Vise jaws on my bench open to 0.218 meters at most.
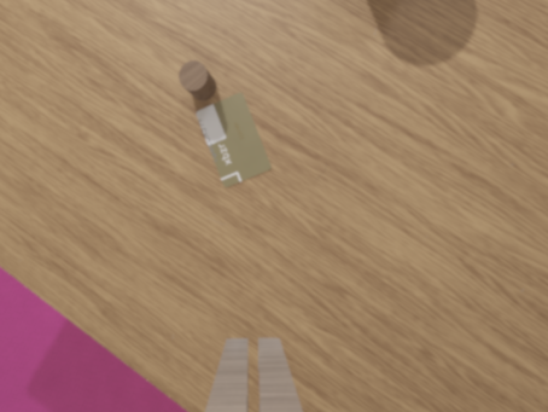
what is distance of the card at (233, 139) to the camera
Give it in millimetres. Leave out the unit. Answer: 358
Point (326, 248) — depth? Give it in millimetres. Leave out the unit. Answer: 351
